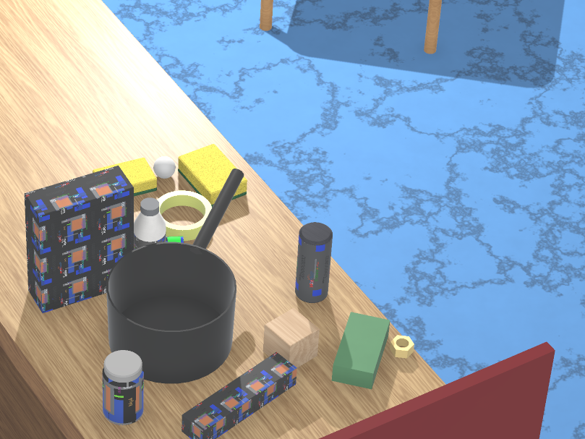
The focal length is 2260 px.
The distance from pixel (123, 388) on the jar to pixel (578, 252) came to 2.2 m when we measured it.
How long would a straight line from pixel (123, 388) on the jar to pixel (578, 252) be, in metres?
2.2

